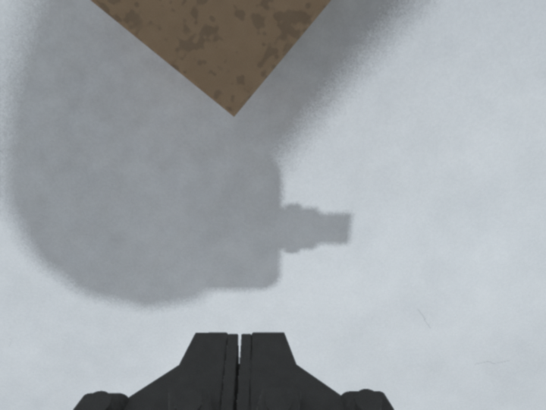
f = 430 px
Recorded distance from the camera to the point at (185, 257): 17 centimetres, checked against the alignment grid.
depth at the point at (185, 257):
17 centimetres
